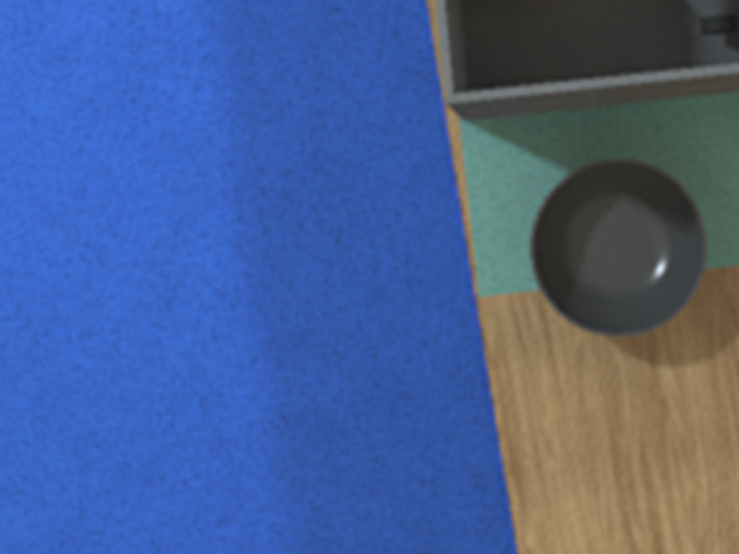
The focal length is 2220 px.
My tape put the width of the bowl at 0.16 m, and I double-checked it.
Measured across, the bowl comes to 0.16 m.
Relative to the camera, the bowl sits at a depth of 2.07 m.
